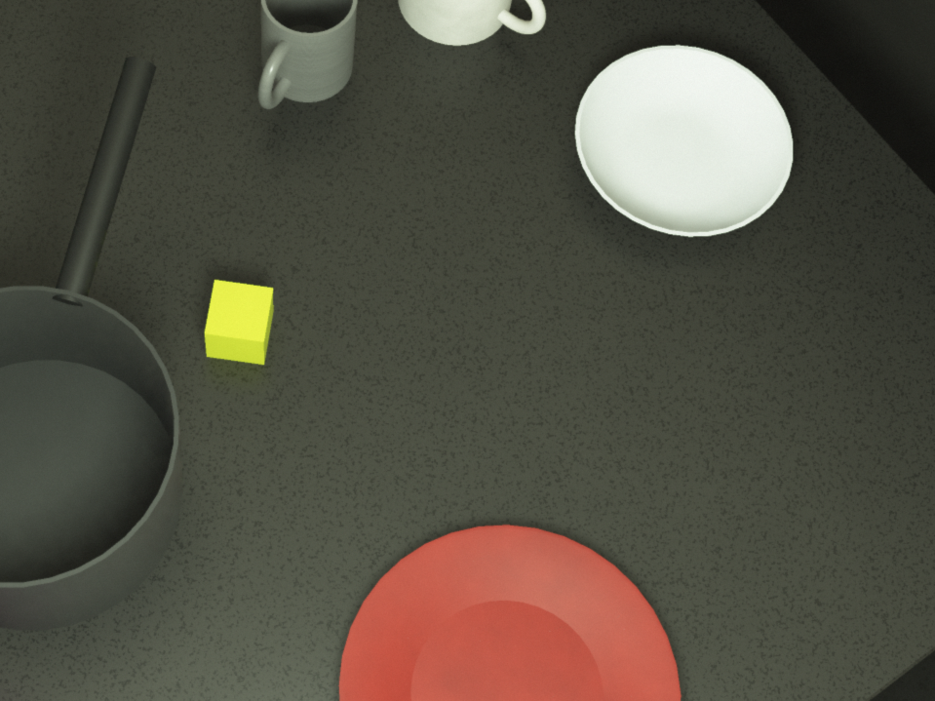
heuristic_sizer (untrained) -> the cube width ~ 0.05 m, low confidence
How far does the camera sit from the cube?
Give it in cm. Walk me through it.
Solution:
Real span ≈ 4.4 cm
Edges: (208, 317), (270, 326)
Apparent span = √((270 - 208)² + (326 - 317)²) = 63 px
Focal length ≈ 1820 px
Distance from the camera = focal length × real span / apparent span = 1820 × 4.4 / 63 = 127.1 cm
